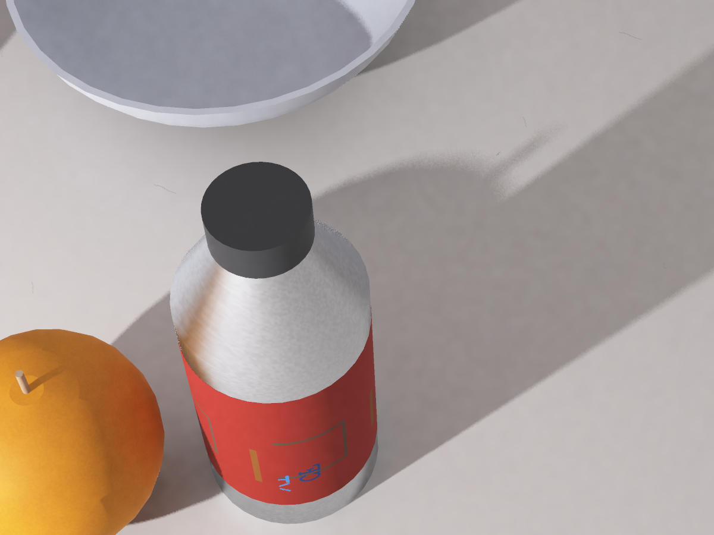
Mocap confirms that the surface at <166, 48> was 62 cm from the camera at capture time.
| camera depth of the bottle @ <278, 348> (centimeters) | 41.6 |
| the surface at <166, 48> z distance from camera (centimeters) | 62 |
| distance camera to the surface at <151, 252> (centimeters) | 56.6 |
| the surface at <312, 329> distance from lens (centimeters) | 41.7 |
